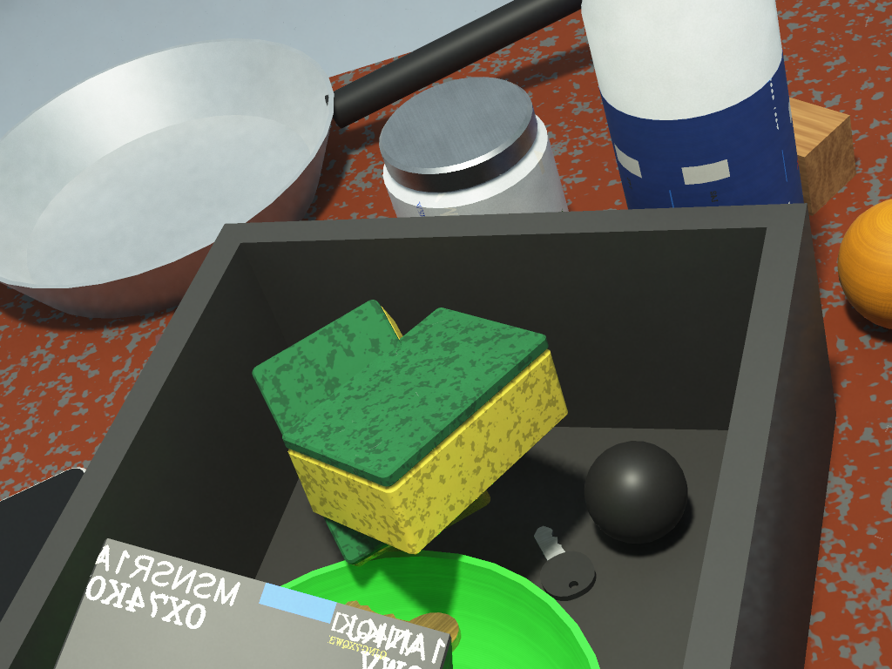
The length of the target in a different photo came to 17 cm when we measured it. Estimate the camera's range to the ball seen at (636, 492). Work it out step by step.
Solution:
Actual size ~ 4.2 cm
Edges: (584, 492), (687, 492)
Size in the image = 687 - 584 = 103 px
Focal length ~ 1500 px
Depth = focal length * actual size / size in the image = 1500 * 4.2 / 103 = 61.2 cm
